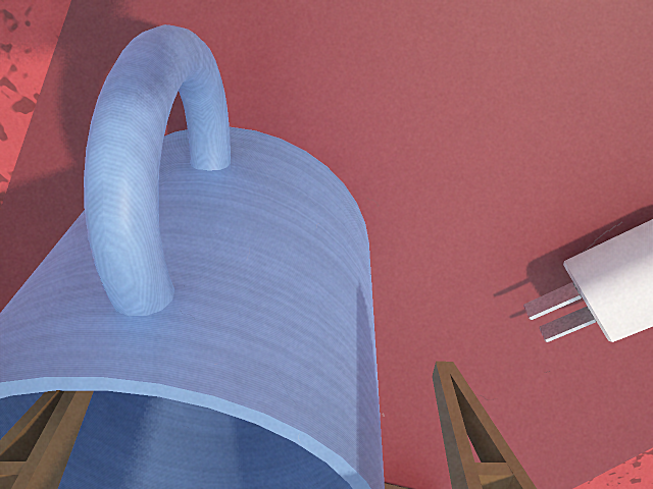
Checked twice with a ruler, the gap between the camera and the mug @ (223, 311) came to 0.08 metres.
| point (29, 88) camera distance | 0.13 metres |
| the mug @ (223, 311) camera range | 0.08 metres |
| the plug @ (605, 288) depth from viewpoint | 0.14 metres |
